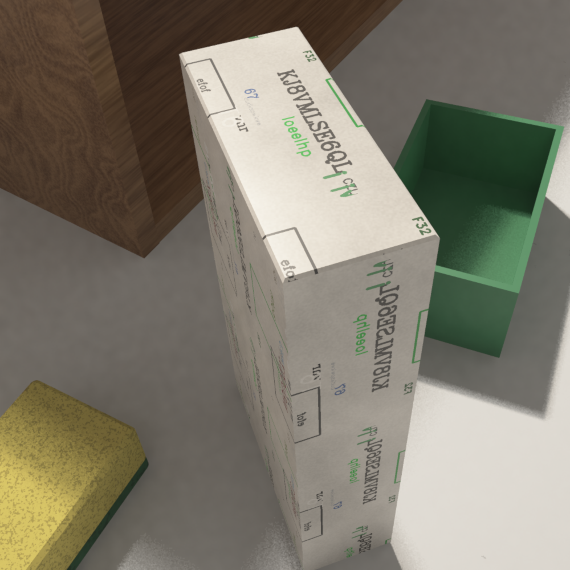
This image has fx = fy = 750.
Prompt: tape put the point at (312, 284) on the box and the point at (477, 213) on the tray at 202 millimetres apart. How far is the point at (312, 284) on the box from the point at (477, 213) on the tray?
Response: 202 millimetres

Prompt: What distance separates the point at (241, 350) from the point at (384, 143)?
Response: 165 millimetres

